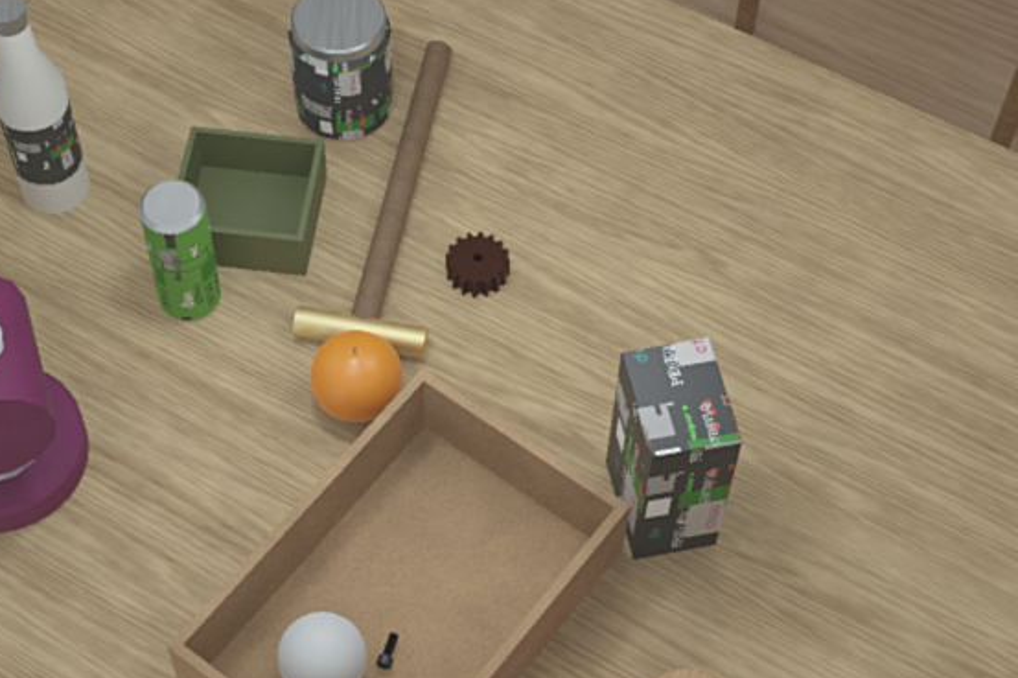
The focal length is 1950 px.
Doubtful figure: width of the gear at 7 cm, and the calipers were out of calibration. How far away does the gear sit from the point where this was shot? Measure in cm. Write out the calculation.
Physical span ≈ 5.3 cm
Edges: (446, 265), (509, 265)
Span in the image = 509 − 446 = 63 px
Distance from the camera = focal length × physical span / span in the image = 1950 × 5.3 / 63 = 164.0 cm
